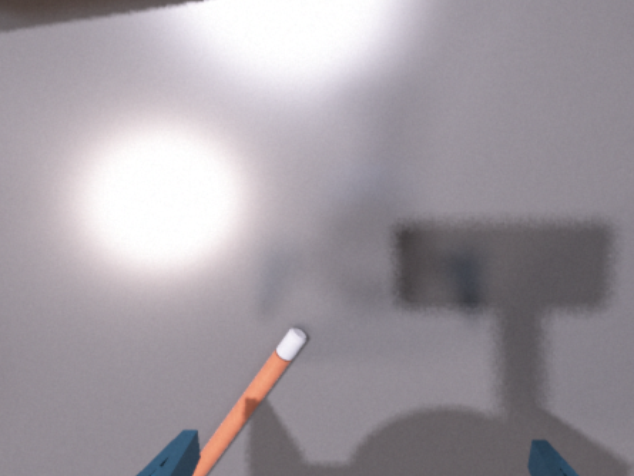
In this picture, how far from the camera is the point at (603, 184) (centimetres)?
15.7 cm
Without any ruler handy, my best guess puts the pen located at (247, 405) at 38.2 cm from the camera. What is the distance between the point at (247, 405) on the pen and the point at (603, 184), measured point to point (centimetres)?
15.1 cm
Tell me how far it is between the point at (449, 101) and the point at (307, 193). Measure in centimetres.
5.5 cm
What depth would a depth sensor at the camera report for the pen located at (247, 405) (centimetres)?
18.8 cm
